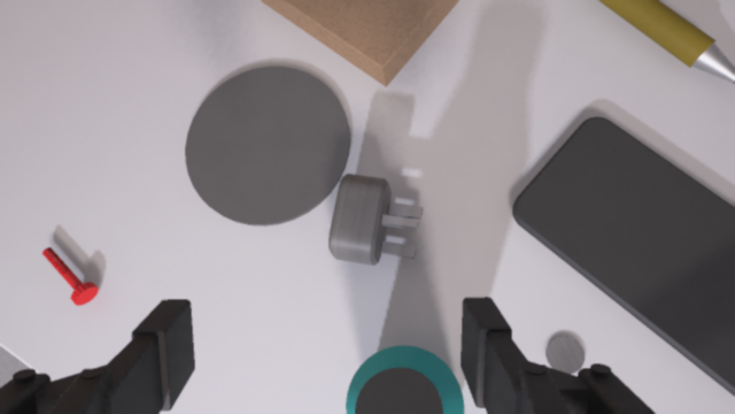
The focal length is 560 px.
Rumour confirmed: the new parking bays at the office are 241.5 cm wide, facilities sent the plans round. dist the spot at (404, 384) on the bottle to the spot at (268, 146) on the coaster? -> Around 18.6 cm
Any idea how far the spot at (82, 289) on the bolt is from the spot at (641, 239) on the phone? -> Around 30.3 cm
